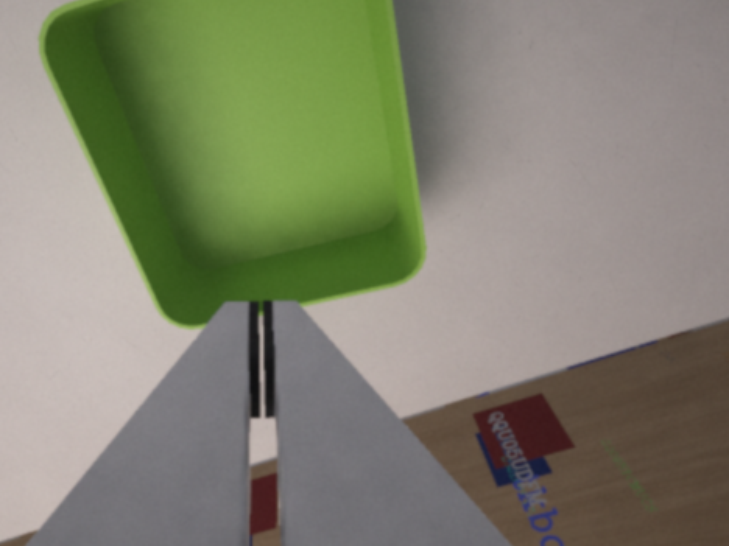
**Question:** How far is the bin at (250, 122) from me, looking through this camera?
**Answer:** Depth: 12.4 in.

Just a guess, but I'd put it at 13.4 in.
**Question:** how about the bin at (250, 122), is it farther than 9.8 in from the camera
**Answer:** Yes.

